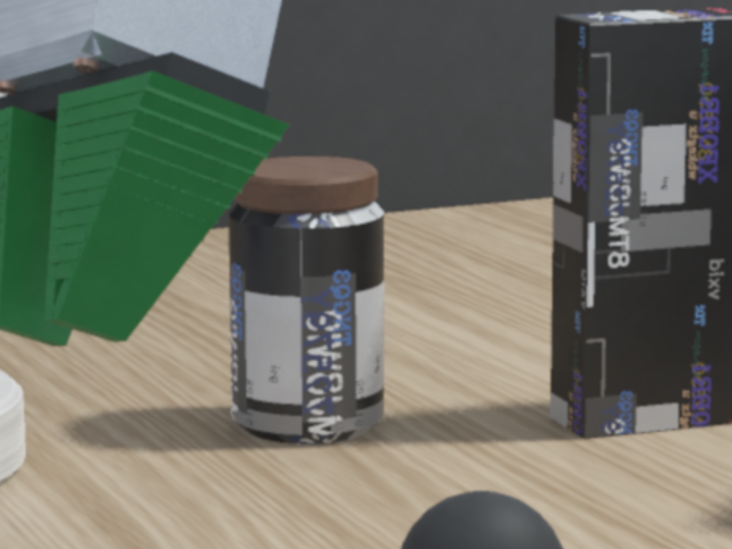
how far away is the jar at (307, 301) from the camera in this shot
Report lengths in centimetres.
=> 102.9 centimeters
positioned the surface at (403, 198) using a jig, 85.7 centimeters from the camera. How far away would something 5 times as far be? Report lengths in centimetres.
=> 428.5 centimeters
